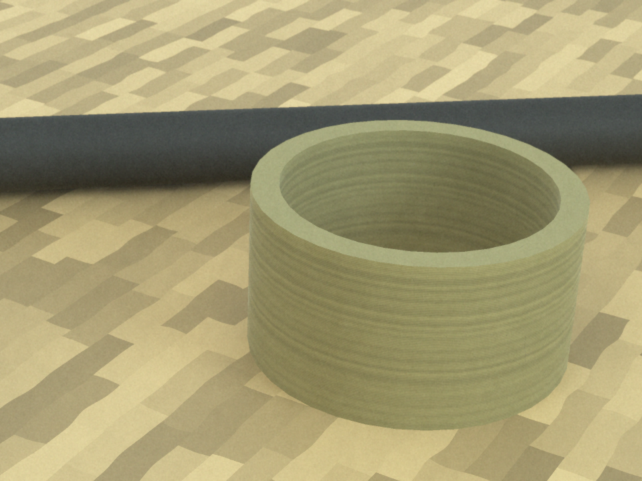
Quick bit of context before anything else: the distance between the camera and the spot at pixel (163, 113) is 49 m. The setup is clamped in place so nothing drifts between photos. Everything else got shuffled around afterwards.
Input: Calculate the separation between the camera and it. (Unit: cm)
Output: It looks closer to 49.1 cm, so I'd double-check that 49 m.
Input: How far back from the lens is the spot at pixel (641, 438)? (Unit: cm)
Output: Around 37.8 cm.
